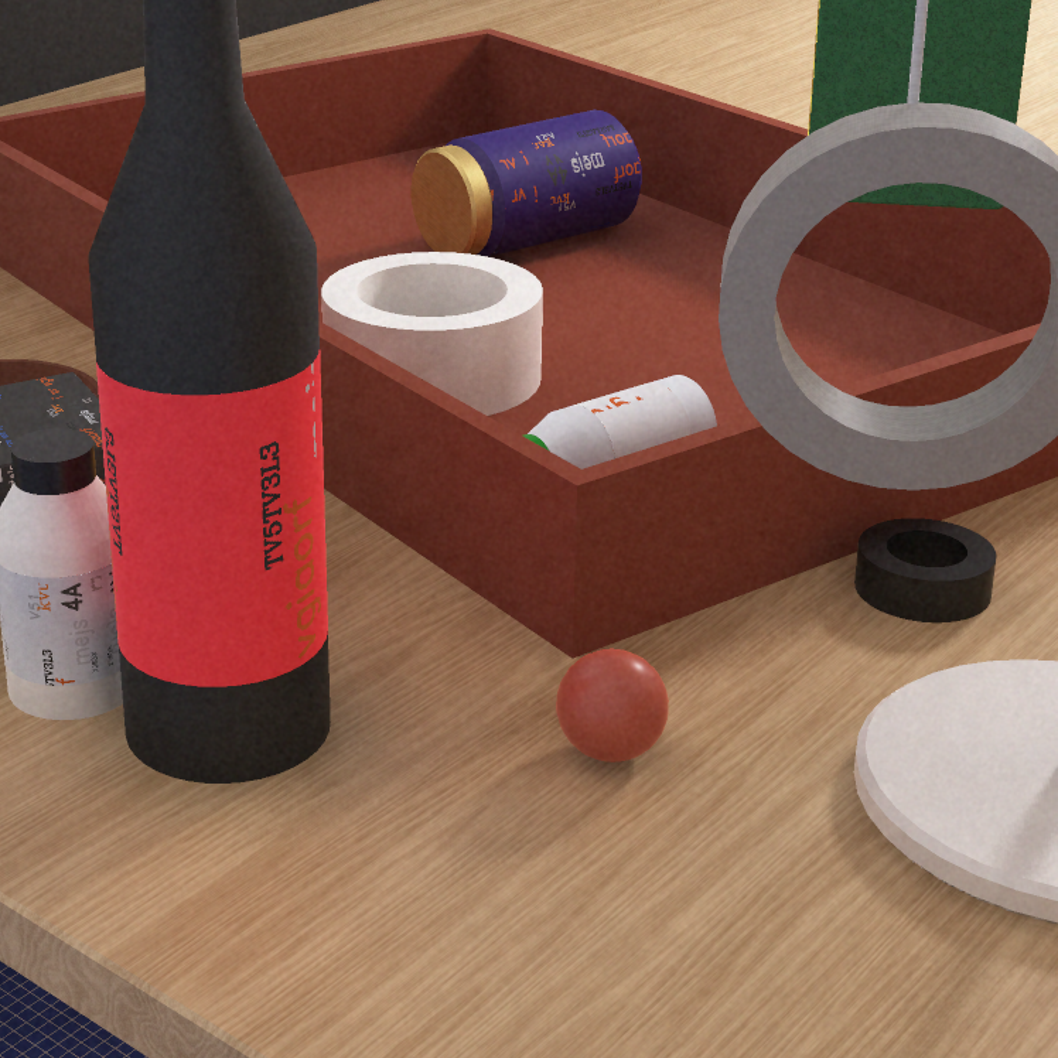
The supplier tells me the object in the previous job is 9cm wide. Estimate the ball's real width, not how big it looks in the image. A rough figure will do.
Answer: 4cm or so.
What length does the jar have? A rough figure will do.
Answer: I make the jar about 14cm.
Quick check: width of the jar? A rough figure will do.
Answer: I'd say 7cm.
